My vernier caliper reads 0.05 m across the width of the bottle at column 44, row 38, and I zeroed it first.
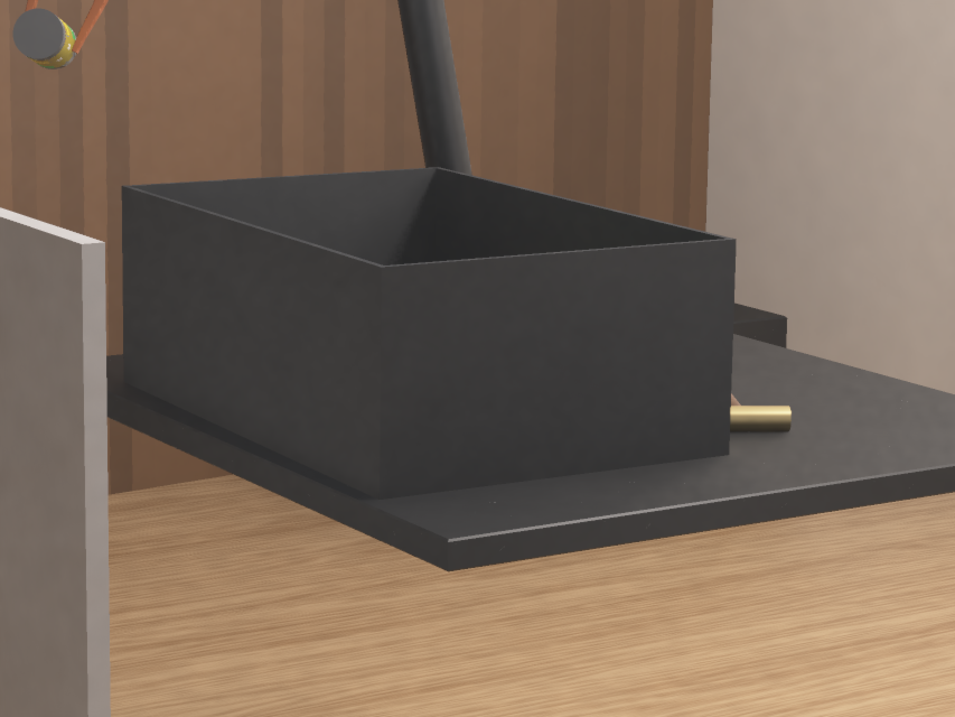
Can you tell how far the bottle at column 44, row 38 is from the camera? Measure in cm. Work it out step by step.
Actual span = 5.0 cm, as given
Edges: (30, 58), (61, 19)
Span in the image = √((61 - 30)² + (58 - 19)²) = 50 px
Focal length ≈ 2760 px
Depth = focal length × actual span / span in the image = 2760 × 5.0 / 50 = 276.0 cm
